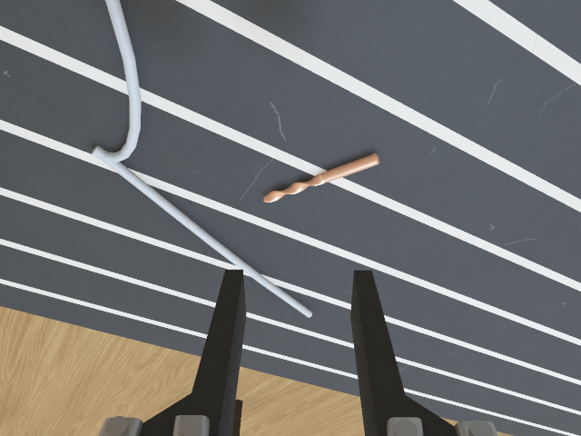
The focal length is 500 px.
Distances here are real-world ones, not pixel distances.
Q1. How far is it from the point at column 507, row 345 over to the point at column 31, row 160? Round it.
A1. roughly 0.36 m

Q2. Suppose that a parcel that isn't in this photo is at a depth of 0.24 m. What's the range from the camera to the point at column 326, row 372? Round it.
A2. roughly 0.44 m

